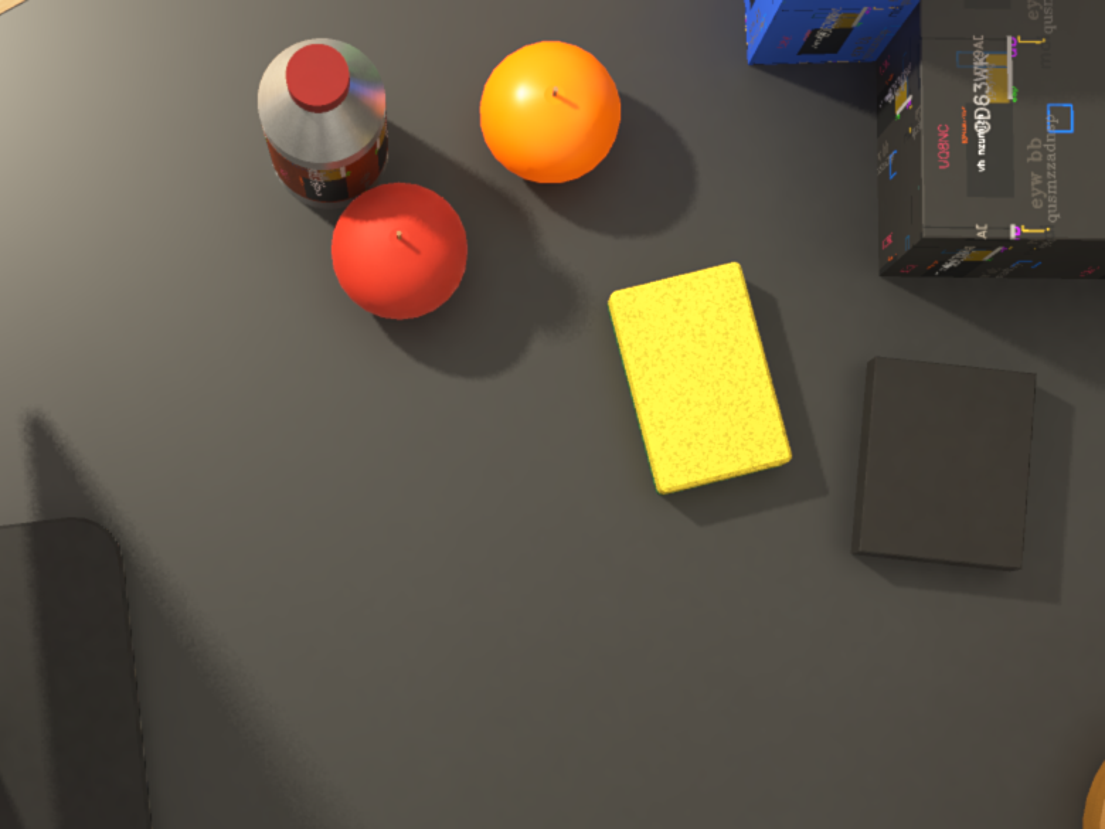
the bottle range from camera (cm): 98.9
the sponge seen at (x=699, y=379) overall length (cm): 10.9
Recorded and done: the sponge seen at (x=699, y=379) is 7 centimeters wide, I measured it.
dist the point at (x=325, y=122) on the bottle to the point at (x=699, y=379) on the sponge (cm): 23.2
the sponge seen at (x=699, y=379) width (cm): 7
